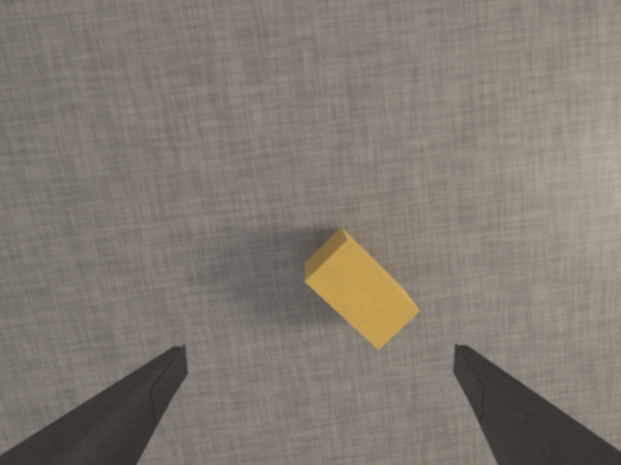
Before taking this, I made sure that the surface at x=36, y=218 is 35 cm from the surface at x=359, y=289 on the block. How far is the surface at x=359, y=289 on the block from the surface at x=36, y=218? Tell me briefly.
Using the given value, 35 cm.
